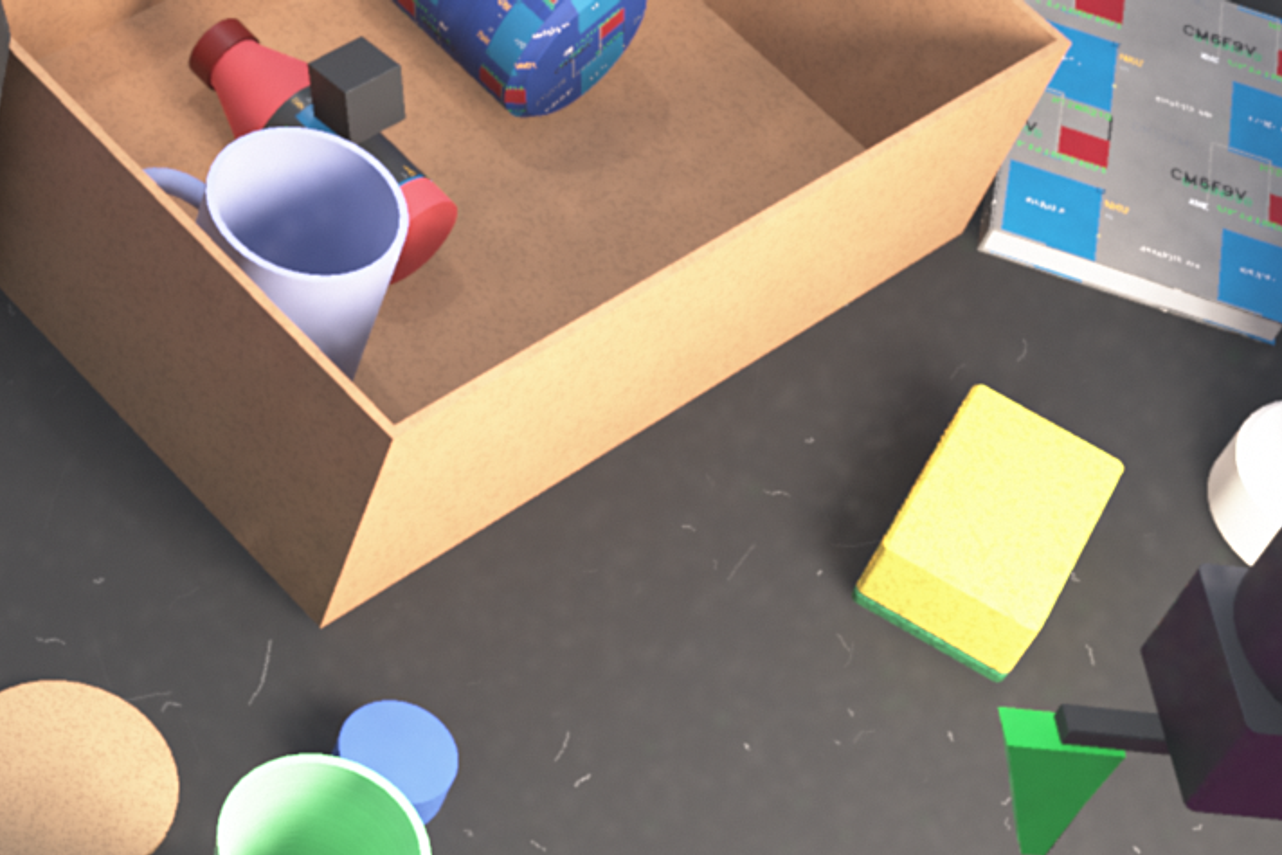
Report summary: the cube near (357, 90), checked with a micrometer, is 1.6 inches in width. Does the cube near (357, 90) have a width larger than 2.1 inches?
No

